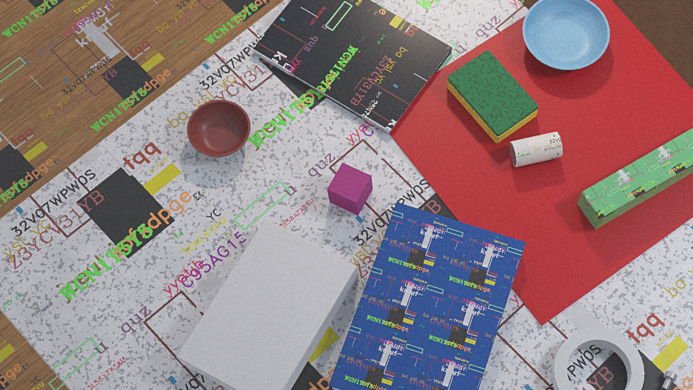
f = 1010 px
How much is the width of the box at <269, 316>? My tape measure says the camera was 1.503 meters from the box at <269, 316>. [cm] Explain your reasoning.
Distance from the camera ≈ 150.3 cm (as stated)
Edges: (222, 286), (317, 343)
Apparent size = √((317 − 222)² + (343 − 286)²) = 111 px
Physical size = distance from the camera × apparent size / focal length = 150.3 × 111 / 1010 = 16.5 cm
